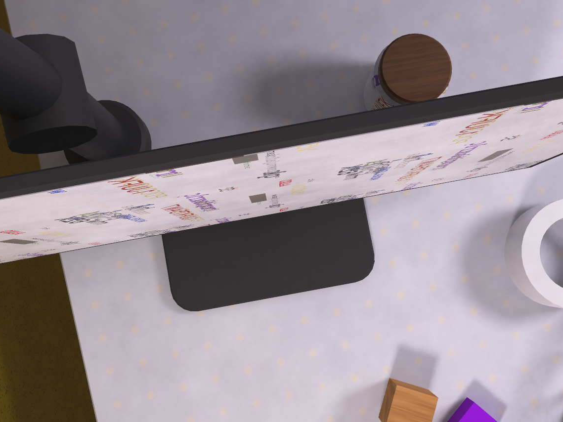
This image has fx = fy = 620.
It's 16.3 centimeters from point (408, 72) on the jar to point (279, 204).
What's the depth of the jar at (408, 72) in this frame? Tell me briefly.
It's 50.2 centimeters away.

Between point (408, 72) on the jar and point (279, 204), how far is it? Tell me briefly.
Based on your figure, 16.3 centimeters.

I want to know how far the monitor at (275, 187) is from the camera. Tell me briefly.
34.5 centimeters.

